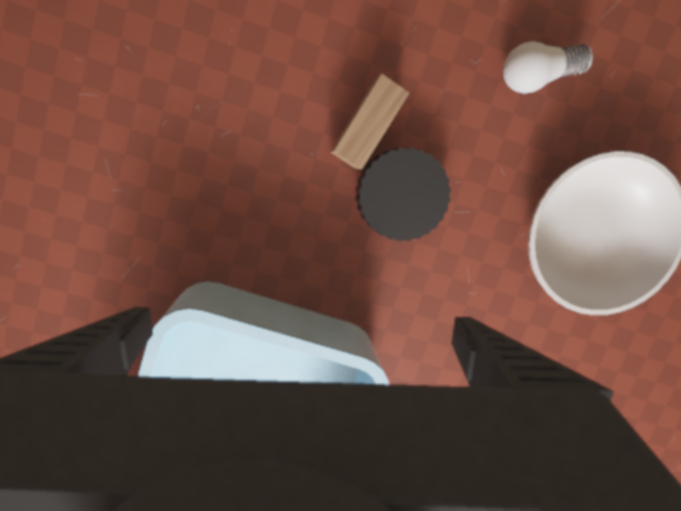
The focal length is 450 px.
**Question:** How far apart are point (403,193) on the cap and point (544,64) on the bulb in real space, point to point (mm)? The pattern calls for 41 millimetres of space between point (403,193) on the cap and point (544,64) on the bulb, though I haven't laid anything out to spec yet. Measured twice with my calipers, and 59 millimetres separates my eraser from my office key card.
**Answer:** 108 millimetres

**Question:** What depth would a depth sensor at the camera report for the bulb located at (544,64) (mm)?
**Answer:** 268 millimetres

